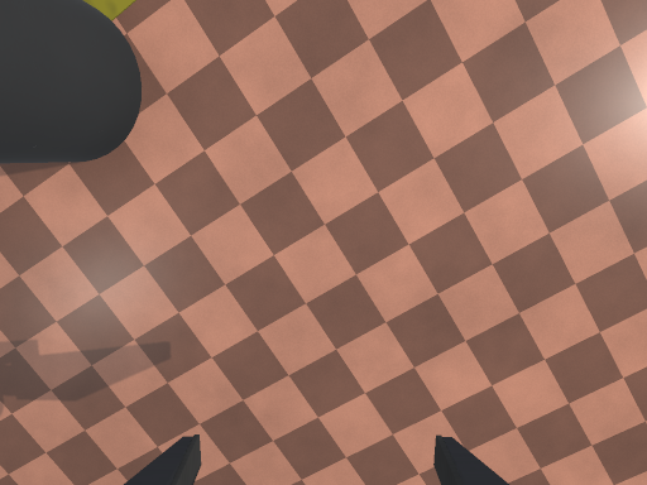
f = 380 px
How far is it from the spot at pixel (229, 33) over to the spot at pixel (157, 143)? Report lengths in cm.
7
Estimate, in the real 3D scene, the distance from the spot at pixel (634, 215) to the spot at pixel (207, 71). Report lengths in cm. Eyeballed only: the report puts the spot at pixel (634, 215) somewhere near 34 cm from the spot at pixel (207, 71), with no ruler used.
24
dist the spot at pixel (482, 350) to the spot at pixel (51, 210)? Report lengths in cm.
26
